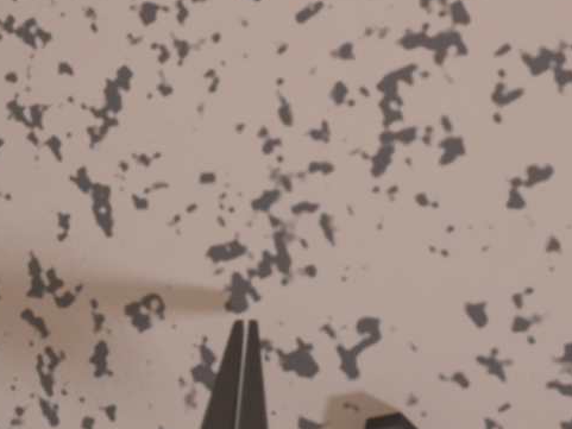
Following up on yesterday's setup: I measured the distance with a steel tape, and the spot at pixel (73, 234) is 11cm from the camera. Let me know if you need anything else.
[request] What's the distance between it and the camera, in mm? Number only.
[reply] 110
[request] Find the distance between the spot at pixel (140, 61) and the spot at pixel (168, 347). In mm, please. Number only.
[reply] 53
